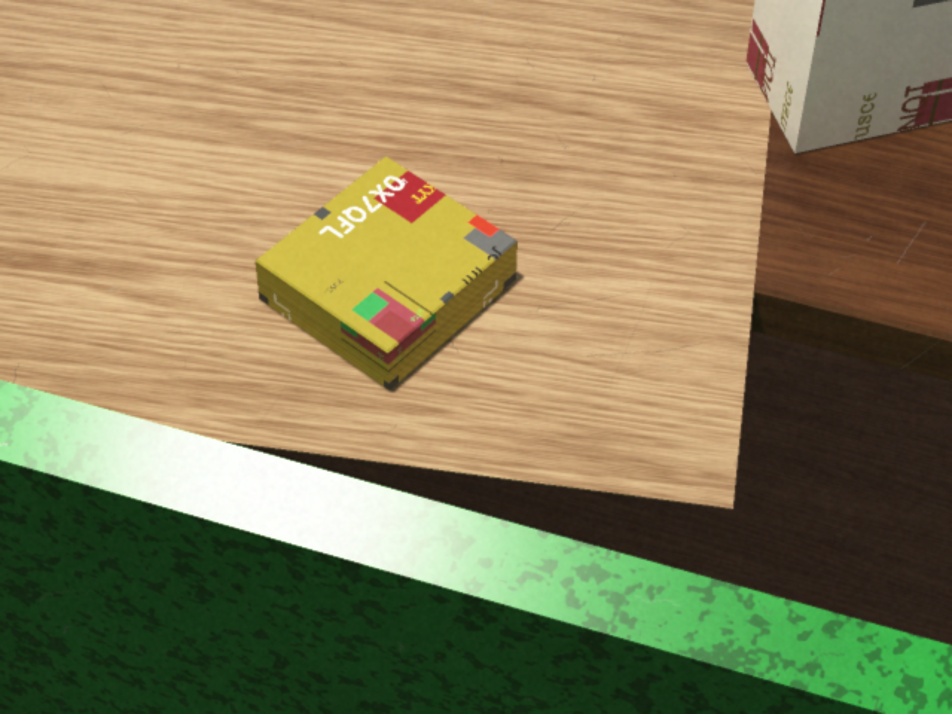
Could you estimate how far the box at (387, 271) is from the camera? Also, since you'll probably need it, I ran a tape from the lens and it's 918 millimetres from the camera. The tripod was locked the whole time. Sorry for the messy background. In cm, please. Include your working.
Distance = 91.8 cm (from the question)
Answer: 91.8 cm
